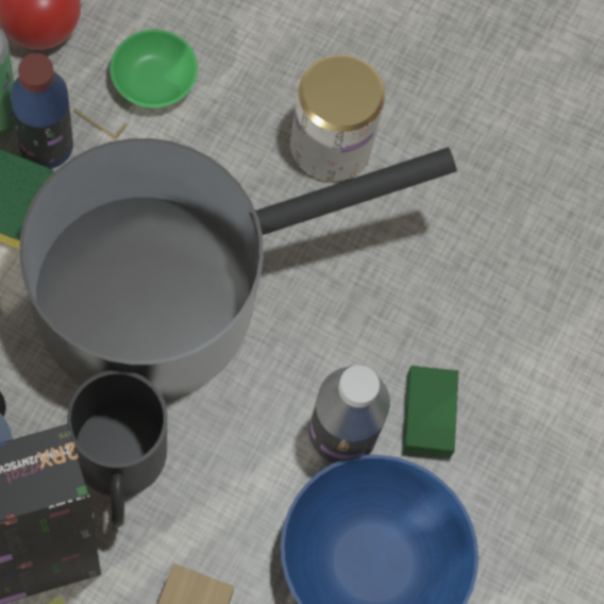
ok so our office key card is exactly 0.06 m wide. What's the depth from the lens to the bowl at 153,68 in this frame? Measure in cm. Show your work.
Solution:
Actual size ≈ 7.9 cm
Edges: (111, 68), (197, 68)
Apparent size = 197 - 111 = 86 px
Focal length ≈ 1740 px
Depth = focal length * actual size / apparent size = 1740 * 7.9 / 86 = 159.8 cm
